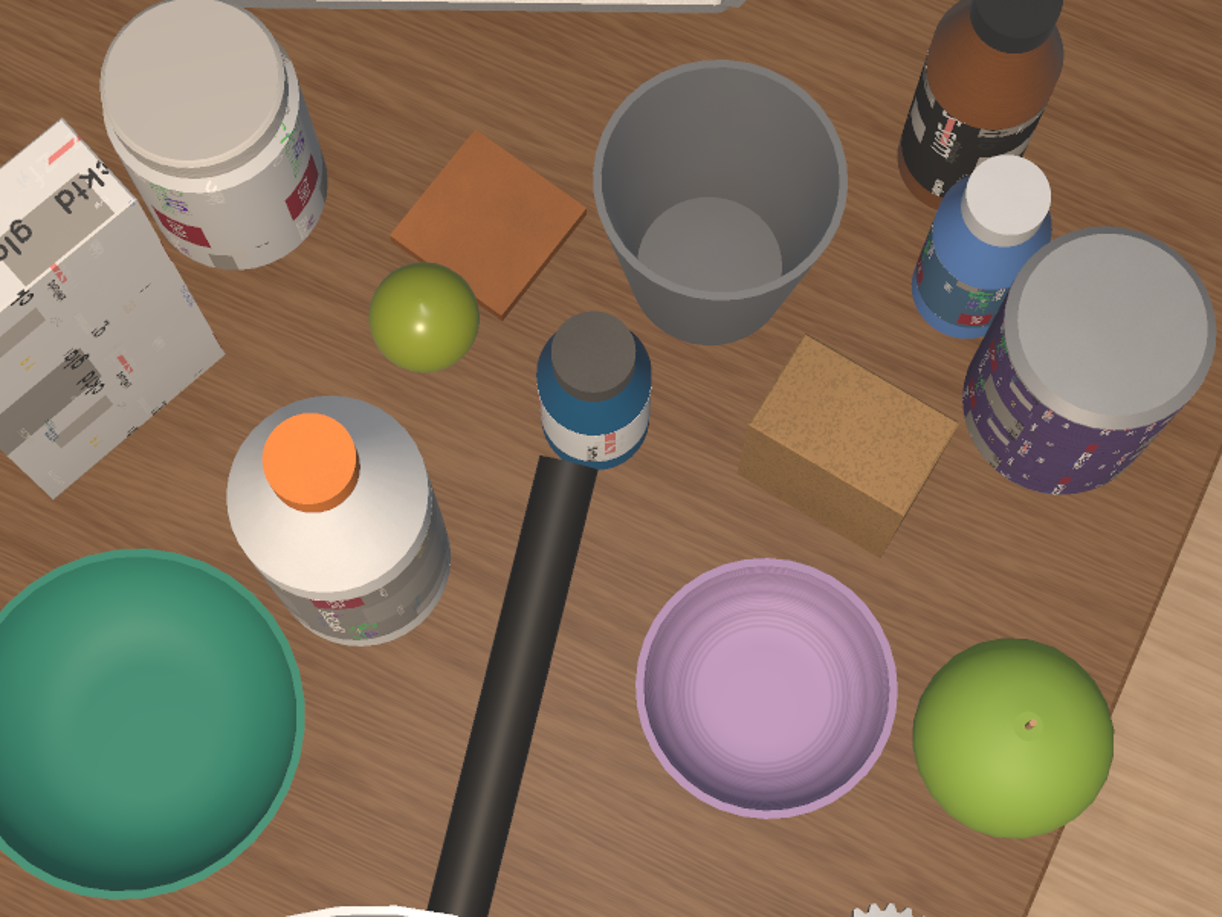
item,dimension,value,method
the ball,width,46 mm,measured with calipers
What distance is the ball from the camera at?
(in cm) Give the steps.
Real span ≈ 4.6 cm (given)
Opposite edges: (373, 334), (475, 300)
Span in pixels = √((475 - 373)² + (334 - 300)²) = 108 px
Focal length ≈ 2370 px
Distance from the camera = focal length × real span / span in pixels = 2370 × 4.6 / 108 = 100.9 cm
